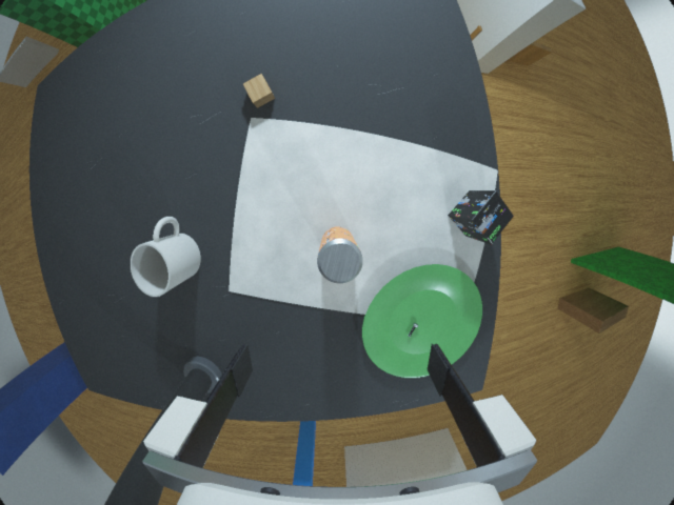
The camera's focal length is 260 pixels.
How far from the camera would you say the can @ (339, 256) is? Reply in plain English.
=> It's roughly 29.2 cm from the lens.
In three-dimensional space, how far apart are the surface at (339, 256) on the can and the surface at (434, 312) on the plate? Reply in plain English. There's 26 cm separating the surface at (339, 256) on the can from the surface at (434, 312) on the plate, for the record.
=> From what you told me, 26 cm.
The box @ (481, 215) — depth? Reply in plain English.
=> It's 32.9 cm away.
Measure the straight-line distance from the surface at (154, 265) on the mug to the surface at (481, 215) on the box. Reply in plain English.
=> 54.1 cm
